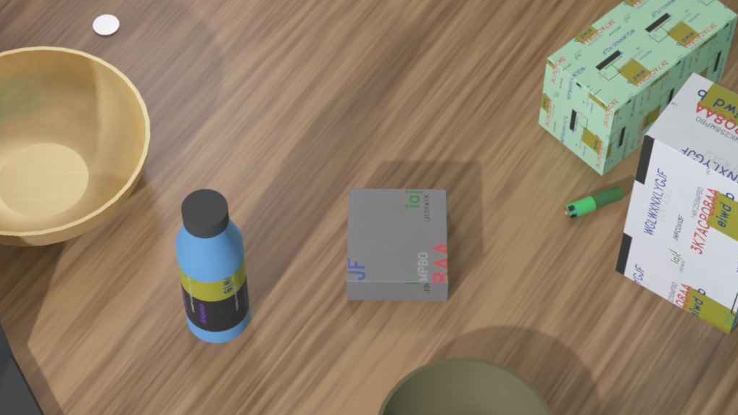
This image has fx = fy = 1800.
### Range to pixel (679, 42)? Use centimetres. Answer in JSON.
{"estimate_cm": 130.4}

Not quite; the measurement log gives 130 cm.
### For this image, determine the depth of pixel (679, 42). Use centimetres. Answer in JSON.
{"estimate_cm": 130}

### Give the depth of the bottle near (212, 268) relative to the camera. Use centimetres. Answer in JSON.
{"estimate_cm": 117.1}

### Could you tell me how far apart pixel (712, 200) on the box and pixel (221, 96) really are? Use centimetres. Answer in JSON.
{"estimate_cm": 40.4}

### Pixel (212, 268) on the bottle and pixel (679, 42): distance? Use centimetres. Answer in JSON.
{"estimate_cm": 38.4}

